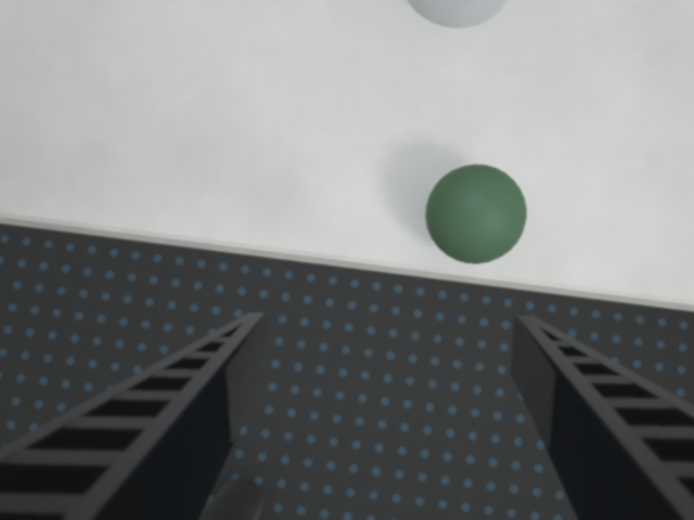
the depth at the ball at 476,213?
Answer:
8.2in, roughly.
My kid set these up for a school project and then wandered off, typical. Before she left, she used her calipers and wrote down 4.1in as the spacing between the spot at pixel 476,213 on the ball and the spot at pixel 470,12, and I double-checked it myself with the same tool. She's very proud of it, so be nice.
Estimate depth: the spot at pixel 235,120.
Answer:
It's 10.4in away.
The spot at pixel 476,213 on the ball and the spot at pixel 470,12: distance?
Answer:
I get 4.1in.
